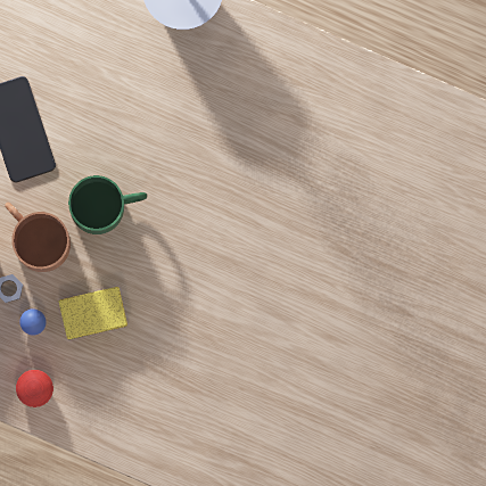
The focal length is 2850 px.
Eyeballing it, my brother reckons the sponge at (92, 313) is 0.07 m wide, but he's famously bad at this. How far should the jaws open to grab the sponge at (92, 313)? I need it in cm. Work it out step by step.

Depth ≈ 429.4 cm
Edge pixels: (88, 294), (97, 333)
Span in the image = √((97 - 88)² + (333 - 294)²) = 40 px
True span = depth × span in the image / focal length = 429.4 × 40 / 2850 = 6.0 cm
